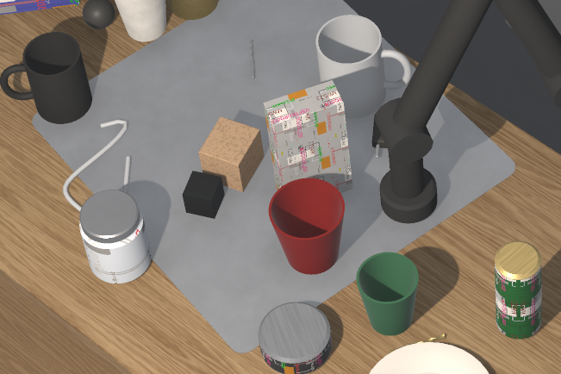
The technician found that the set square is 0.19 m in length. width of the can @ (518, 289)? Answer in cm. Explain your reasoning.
Distance from the camera ≈ 256.2 cm
Endpoints: (495, 290), (540, 290)
Apparent size = 540 − 495 = 45 px
Focal length ≈ 2250 px
Physical size = distance from the camera × apparent size ÷ focal length = 256.2 × 45 ÷ 2250 = 5.1 cm
